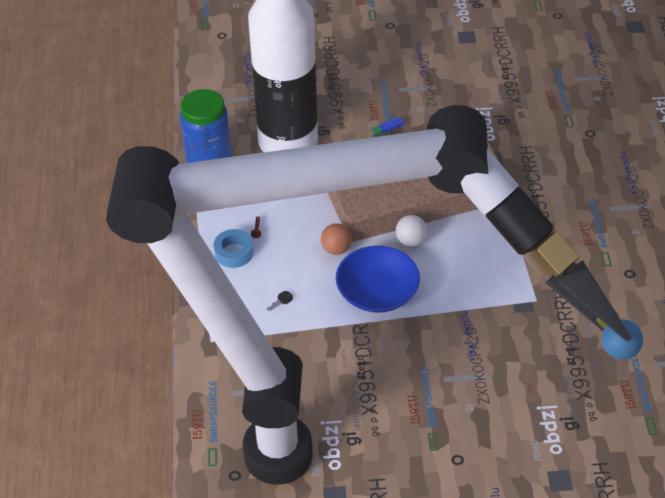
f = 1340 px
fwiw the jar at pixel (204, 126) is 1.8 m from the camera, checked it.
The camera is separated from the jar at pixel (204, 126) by 1.8 m.
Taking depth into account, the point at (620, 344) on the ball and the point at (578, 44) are 0.82 m apart.
